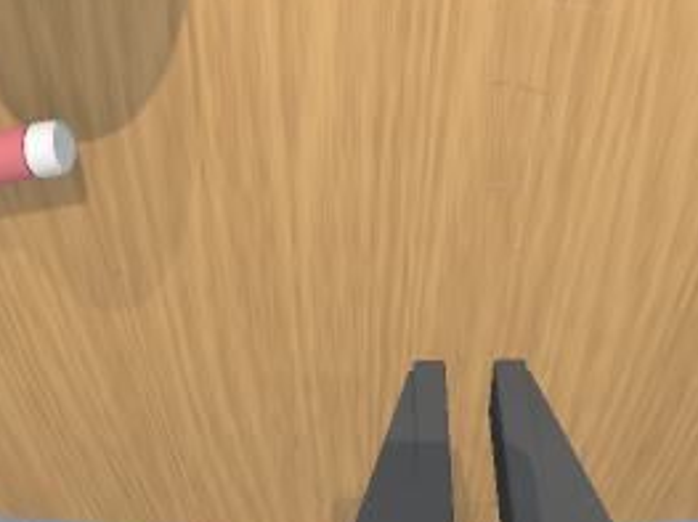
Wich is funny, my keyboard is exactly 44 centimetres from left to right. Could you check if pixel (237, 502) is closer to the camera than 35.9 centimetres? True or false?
true
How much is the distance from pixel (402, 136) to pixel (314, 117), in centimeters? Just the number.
2.3
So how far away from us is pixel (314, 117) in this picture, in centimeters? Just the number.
19.2
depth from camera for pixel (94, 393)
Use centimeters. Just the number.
26.4
